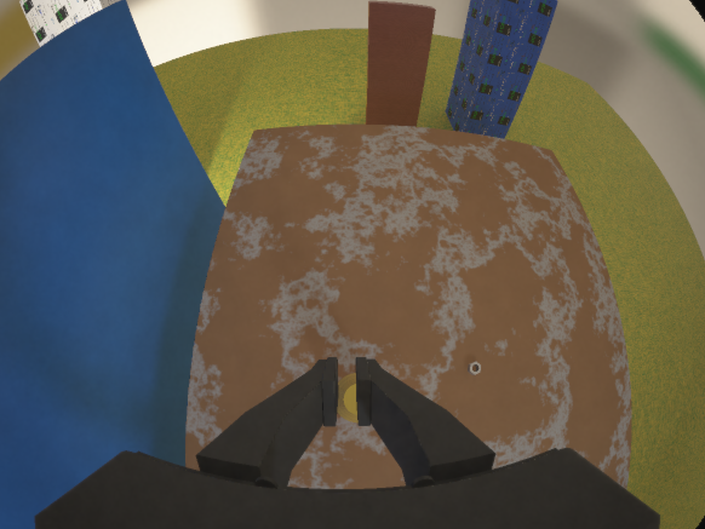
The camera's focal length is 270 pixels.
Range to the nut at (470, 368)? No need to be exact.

38cm

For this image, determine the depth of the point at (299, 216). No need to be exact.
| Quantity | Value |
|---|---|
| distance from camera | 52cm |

52cm

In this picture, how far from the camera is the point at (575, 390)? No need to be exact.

36cm

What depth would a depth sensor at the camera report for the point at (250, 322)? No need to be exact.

42cm

